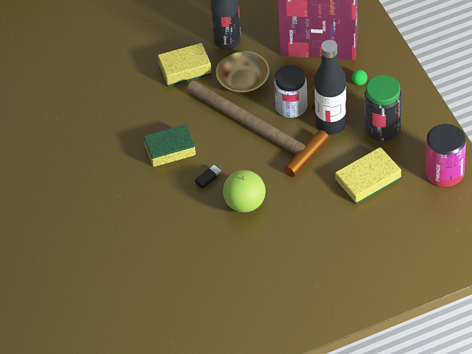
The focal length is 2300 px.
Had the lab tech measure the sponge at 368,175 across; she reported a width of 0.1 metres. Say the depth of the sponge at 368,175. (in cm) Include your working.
Actual size = 10.0 cm (your figure)
Endpoints: (358, 159), (377, 191)
Size in pixels = sqrt((377 - 358)^2 + (191 - 159)^2) = 37 px
Depth = focal length * actual size / size in pixels = 2300 * 10.0 / 37 = 621.6 cm
